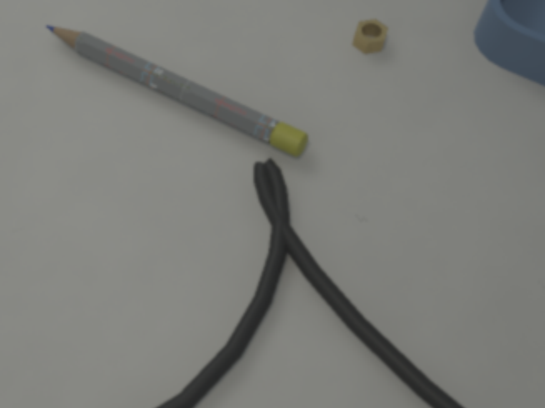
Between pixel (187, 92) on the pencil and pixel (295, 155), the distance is 0.051 metres.
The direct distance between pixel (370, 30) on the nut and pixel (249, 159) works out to 0.085 metres.
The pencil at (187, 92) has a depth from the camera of 0.254 metres.
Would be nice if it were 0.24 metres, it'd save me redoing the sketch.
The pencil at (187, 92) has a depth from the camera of 0.254 metres.
